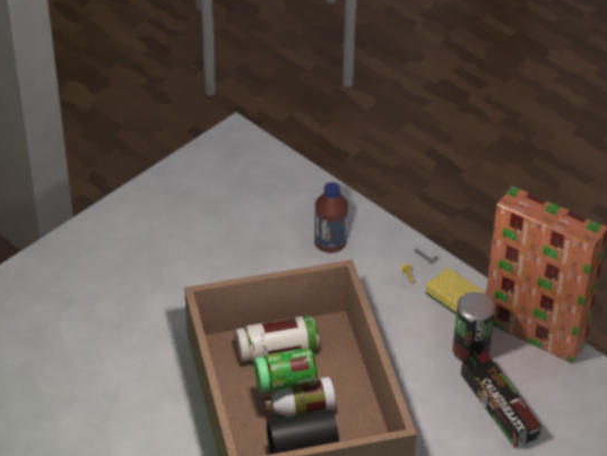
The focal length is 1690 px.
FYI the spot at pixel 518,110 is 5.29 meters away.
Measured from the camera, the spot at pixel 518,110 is 5.29 meters away.
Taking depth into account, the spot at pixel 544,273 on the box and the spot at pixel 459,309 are 0.18 meters apart.
